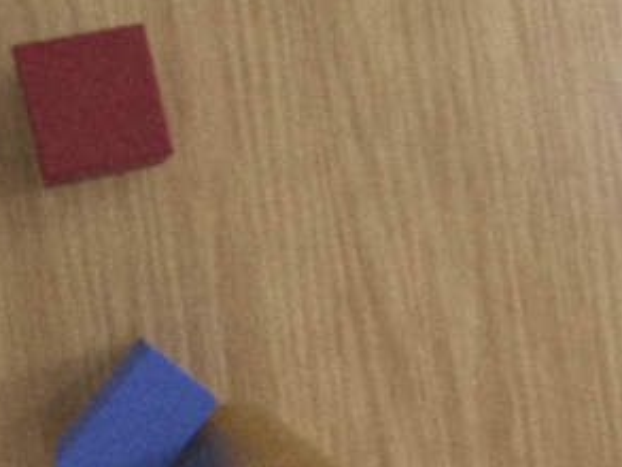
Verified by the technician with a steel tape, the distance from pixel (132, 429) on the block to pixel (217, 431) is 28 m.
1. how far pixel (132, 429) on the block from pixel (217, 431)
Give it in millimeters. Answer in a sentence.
That 28 m doesn't fit this picture. I'd estimate 28 millimeters.
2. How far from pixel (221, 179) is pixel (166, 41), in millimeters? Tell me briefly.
roughly 55 millimeters
